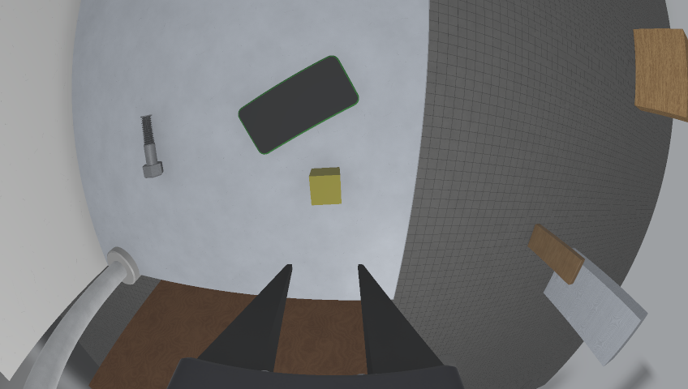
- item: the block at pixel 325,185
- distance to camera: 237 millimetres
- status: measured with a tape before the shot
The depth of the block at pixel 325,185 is 237 millimetres.
